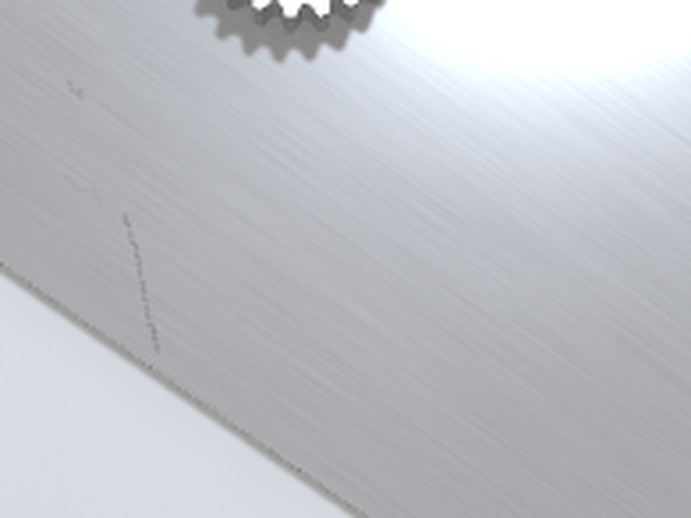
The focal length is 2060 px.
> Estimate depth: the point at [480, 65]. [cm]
Close to 31.4 cm.
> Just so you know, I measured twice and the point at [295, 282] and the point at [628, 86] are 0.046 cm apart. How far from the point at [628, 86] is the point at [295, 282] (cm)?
Roughly 5.9 cm. The 0.046 cm figure must have the wrong number or unit.
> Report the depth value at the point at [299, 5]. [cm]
It's roughly 30.4 cm from the lens.
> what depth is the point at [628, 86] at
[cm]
31.4 cm or so.
